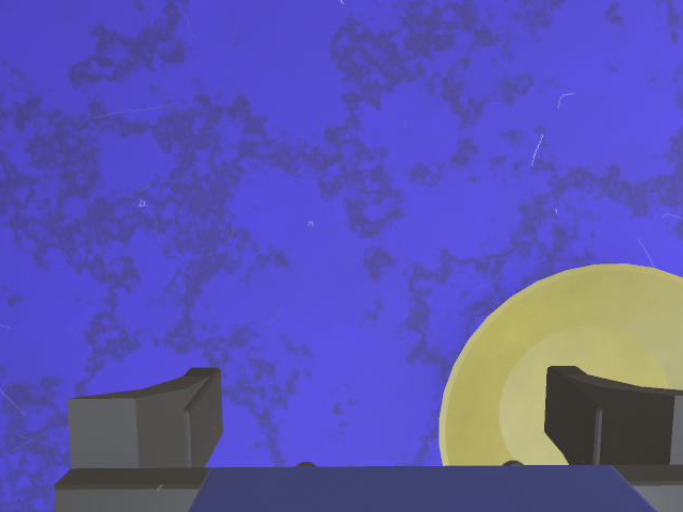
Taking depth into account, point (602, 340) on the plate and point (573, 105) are 0.117 meters apart.
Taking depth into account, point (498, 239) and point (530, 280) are 0.026 meters apart.
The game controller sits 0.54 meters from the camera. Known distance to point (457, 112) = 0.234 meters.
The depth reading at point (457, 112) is 0.234 meters.
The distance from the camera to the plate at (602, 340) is 0.243 meters.
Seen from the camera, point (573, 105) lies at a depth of 0.233 meters.
